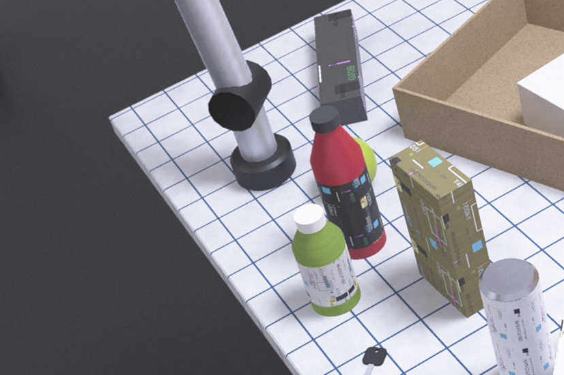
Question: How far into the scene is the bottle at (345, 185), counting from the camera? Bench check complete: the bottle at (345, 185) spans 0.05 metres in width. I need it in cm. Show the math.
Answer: Actual size: about 5.0 cm, as given
Opposite edges: (318, 190), (368, 174)
Size in the image = sqrt((368 - 318)^2 + (190 - 174)^2) = 52 px
Focal length: about 1270 px
Depth = focal length * actual size / size in the image = 1270 * 5.0 / 52 = 122.1 cm
